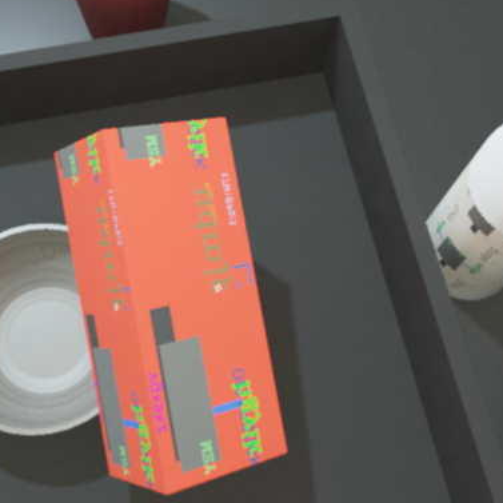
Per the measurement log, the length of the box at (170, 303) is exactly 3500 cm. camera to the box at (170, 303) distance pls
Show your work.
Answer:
3500 cm can't be right, so I'll go by the picture.
True size ≈ 18.4 cm
Edge pixels: (136, 128), (202, 482)
Size in pixels = √((202 - 136)² + (482 - 128)²) = 360 px
Focal length ≈ 870 px
Depth = focal length × true size / size in pixels = 870 × 18.4 / 360 = 44.5 cm
